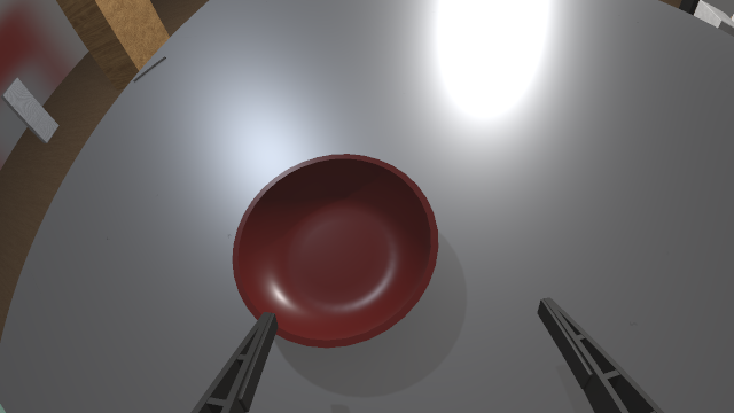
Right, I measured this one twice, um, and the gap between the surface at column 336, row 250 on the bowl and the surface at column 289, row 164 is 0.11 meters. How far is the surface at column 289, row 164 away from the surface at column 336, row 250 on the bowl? 0.11 meters
